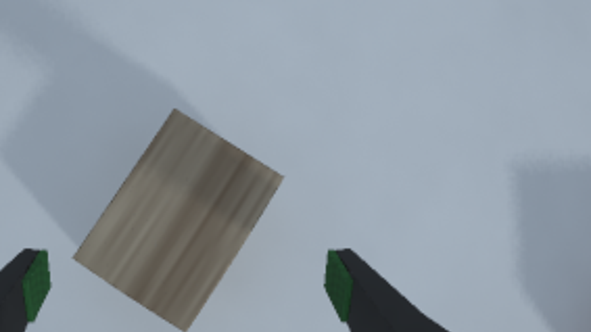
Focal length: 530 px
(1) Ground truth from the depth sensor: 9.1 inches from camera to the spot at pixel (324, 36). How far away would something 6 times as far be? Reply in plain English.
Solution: It works out to 54.6 inches.
